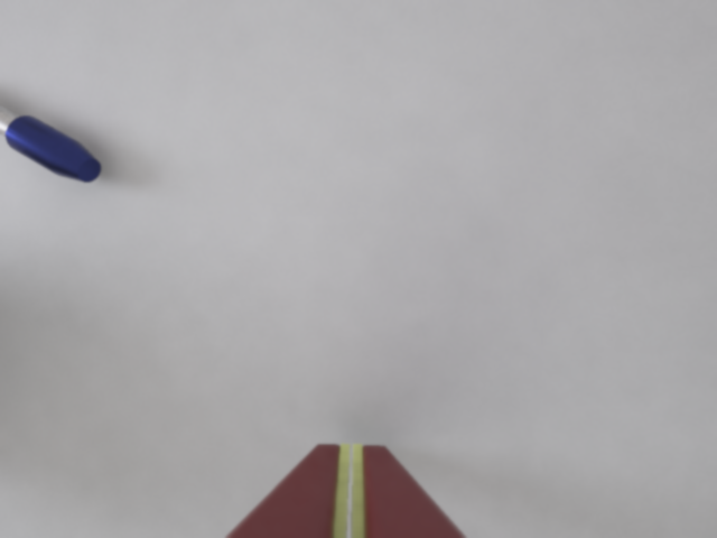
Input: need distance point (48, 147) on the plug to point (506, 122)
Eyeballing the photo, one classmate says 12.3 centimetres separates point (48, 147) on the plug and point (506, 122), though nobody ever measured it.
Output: ~10.3 centimetres
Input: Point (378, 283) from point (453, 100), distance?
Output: ~4.1 centimetres
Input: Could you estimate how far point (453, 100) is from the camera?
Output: ~8.7 centimetres
